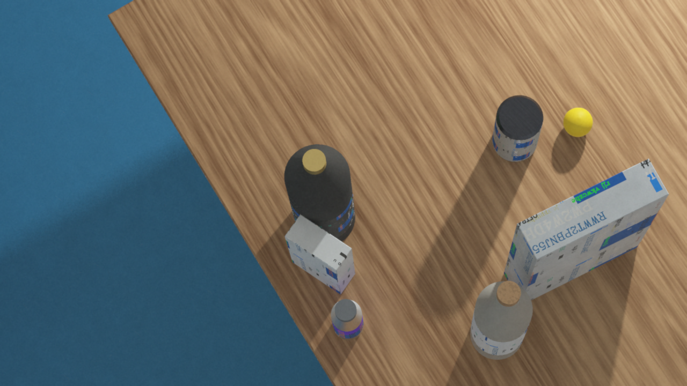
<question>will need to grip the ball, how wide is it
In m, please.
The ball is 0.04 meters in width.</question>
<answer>0.04 meters</answer>
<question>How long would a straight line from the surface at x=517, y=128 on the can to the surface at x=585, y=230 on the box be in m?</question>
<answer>Approx. 0.26 meters</answer>
